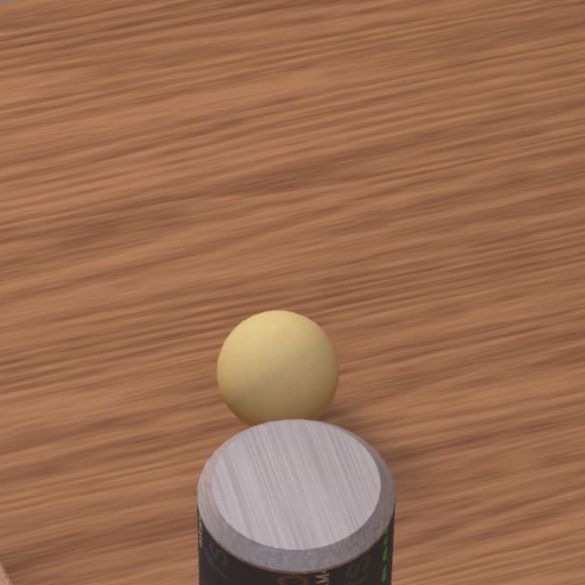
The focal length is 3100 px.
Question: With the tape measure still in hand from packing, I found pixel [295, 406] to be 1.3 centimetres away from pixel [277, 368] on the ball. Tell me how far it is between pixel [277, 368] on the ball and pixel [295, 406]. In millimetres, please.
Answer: 13

